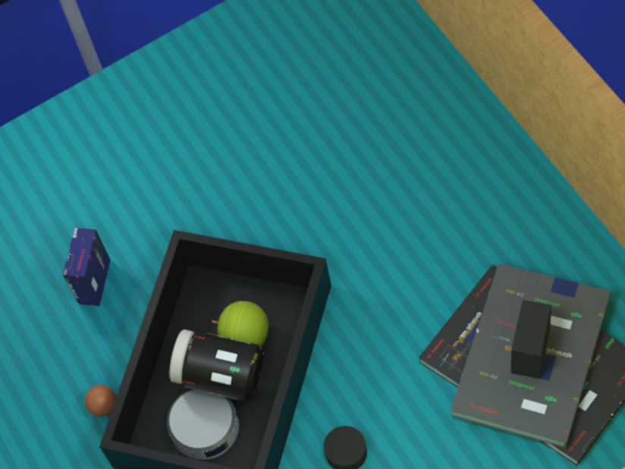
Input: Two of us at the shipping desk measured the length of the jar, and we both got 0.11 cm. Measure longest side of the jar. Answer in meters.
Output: I think there's been a mix-up: it looks like 0.11 m, not 0.11 cm.
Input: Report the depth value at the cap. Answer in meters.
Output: 1.86 m
